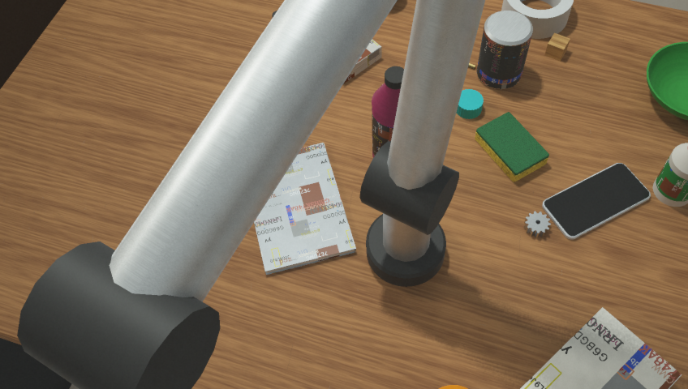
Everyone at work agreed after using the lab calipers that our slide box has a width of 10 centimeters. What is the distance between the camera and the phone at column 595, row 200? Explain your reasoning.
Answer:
Actual size ≈ 7.3 cm
Edges: (585, 179), (607, 221)
Size in the image = sqrt((607 - 585)^2 + (221 - 179)^2) = 47 px
Focal length ≈ 720 px
Distance from the camera = focal length * actual size / size in the image = 720 * 7.3 / 47 = 111.8 cm
